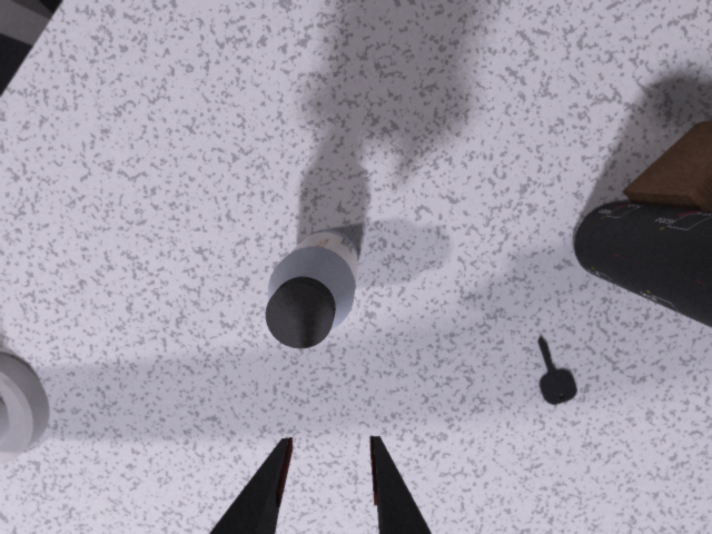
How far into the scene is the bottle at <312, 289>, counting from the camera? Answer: Approximately 18.1 cm
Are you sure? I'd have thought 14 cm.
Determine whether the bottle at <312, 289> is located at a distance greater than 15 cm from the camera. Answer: Yes
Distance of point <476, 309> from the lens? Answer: Approximately 30.9 cm
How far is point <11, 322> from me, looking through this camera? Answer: Approximately 32.3 cm
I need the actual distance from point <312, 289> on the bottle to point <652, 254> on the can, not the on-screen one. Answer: Approximately 17.1 cm
